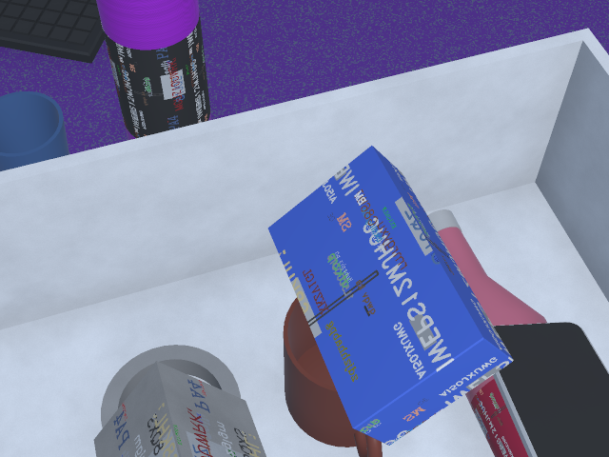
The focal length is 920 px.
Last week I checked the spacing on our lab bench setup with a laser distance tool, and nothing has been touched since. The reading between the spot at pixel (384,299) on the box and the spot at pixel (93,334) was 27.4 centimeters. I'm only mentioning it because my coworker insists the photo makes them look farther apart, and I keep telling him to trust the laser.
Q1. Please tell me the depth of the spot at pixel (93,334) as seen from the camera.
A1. 72.1 centimeters

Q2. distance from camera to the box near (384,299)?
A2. 55.3 centimeters

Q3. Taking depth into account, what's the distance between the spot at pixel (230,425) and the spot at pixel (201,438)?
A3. 4 centimeters

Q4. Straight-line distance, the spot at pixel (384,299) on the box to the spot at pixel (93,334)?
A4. 27.4 centimeters

